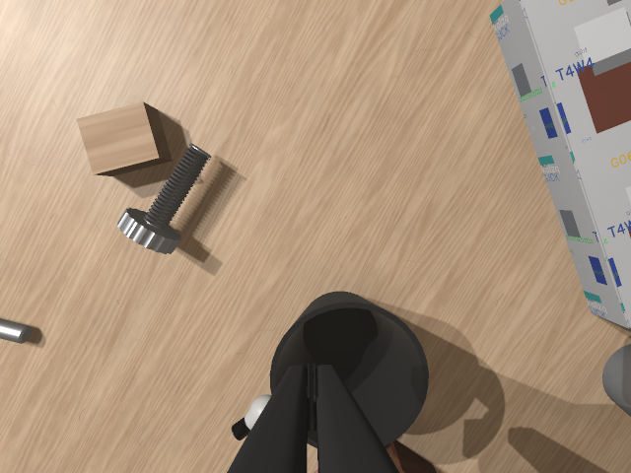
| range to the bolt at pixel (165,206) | 25.8 cm. |
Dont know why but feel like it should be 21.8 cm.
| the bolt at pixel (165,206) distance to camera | 25.8 cm. |
